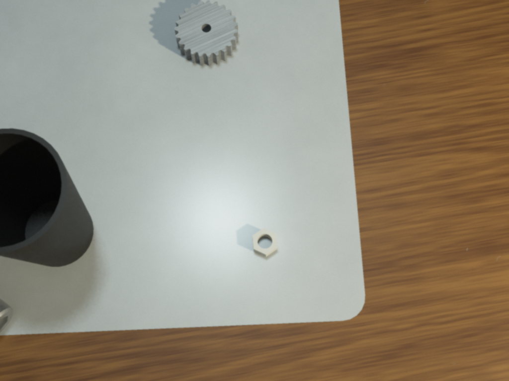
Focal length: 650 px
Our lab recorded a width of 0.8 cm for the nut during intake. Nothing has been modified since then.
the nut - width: 0.8 cm
